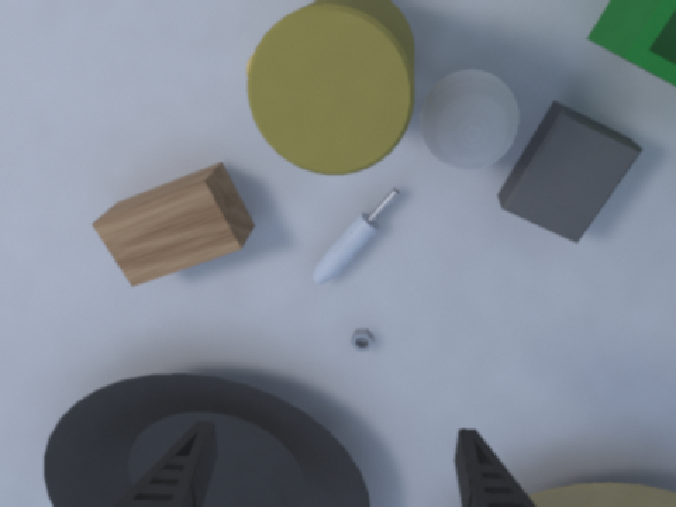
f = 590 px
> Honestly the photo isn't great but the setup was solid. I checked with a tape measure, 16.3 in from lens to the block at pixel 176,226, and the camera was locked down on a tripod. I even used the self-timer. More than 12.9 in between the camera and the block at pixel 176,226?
yes
